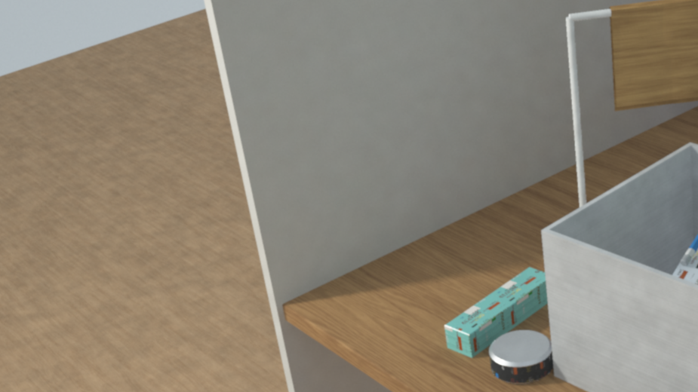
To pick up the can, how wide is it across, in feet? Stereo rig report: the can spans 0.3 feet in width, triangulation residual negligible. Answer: 0.3
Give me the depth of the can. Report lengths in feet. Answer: 6.3
